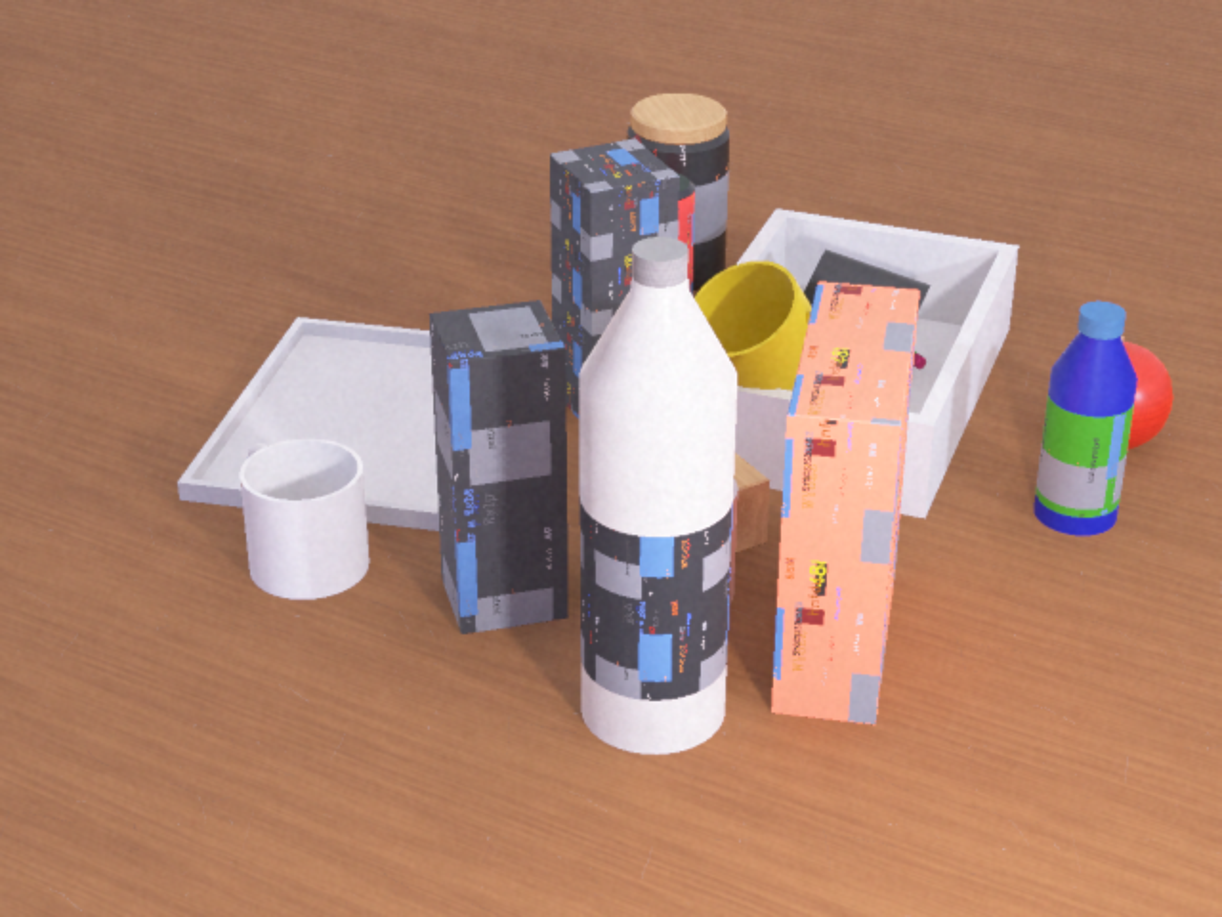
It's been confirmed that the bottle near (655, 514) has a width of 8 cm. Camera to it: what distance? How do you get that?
Actual span ≈ 8.0 cm (your figure)
Edges: (581, 495), (732, 495)
Span in pixels = 732 - 581 = 151 px
Focal length ≈ 2120 px
Depth = focal length × actual span / span in pixels = 2120 × 8.0 / 151 = 112.3 cm
